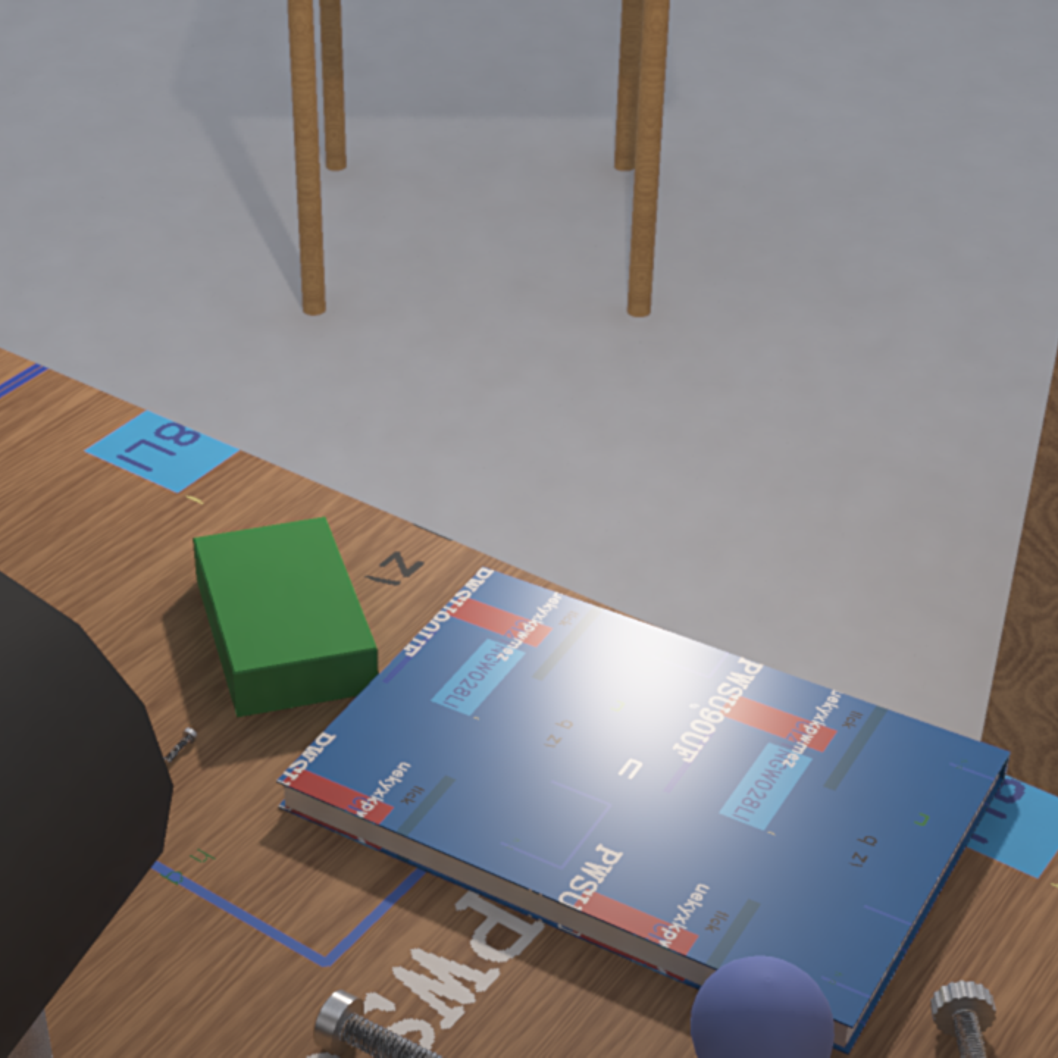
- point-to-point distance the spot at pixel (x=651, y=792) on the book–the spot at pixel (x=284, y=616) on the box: 160 mm
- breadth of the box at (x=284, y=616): 58 mm
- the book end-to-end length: 217 mm
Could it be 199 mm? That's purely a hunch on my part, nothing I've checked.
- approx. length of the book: 217 mm
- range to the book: 727 mm
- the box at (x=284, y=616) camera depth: 799 mm
